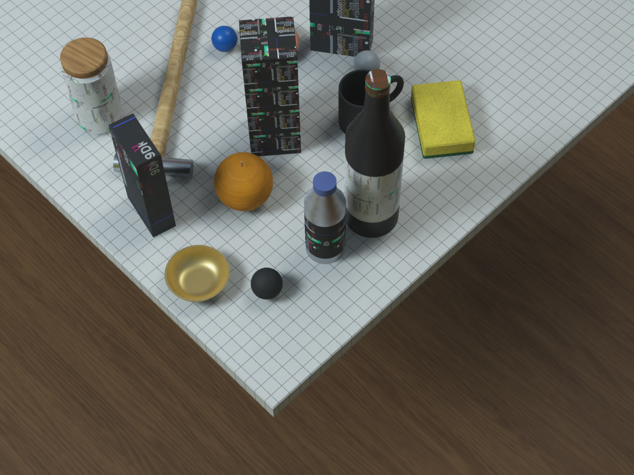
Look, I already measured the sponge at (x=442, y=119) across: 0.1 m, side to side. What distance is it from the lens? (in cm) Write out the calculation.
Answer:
True span ≈ 10.0 cm, as given
Edge pixels: (416, 124), (468, 114)
Span in pixels = √((468 − 416)² + (124 − 114)²) = 53 px
Focal length ≈ 1210 px
Depth = focal length × true span ÷ span in pixels = 1210 × 10.0 ÷ 53 = 228.3 cm
